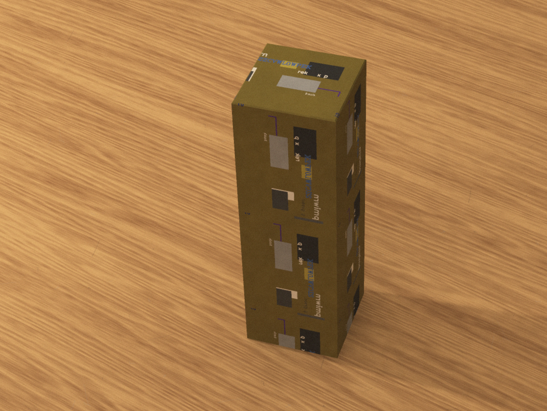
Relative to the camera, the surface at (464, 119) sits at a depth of 46.7 inches.
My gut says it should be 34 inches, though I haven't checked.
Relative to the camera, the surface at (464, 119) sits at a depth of 46.7 inches.
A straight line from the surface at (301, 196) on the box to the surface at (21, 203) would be 12.4 inches long.
